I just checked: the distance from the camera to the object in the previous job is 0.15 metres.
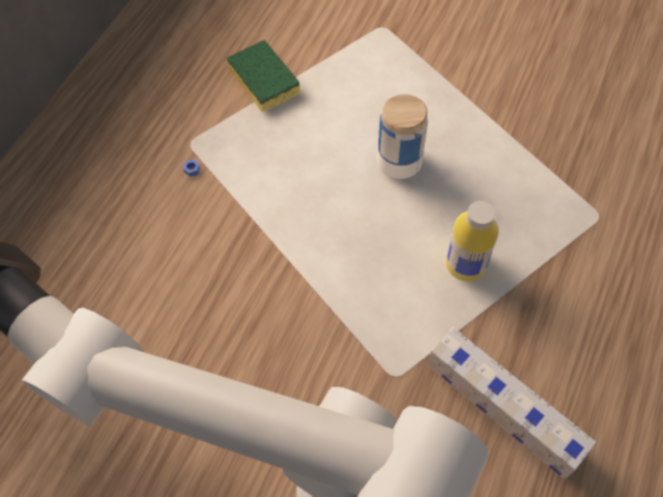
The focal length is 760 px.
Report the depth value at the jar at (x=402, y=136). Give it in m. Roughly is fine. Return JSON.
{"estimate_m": 0.94}
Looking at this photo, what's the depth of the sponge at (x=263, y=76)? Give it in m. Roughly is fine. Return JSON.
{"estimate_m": 1.08}
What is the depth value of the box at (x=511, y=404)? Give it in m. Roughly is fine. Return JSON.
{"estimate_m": 0.82}
